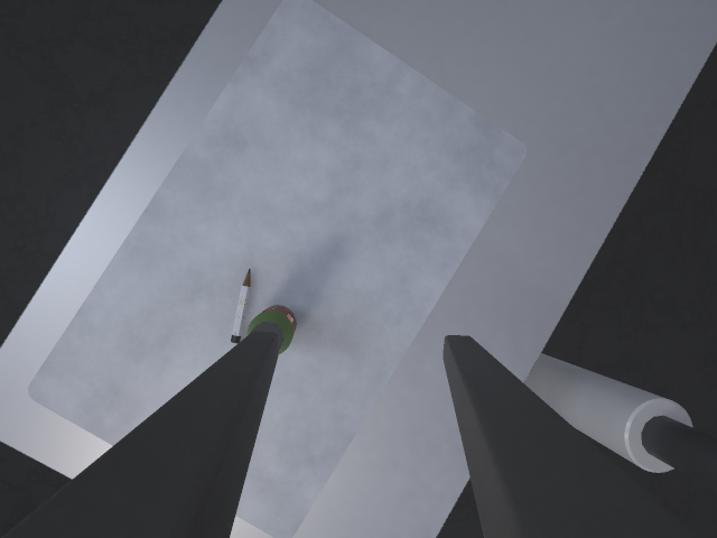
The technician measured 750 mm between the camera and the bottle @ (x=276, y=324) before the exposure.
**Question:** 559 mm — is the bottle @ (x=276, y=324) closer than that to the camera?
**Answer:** no

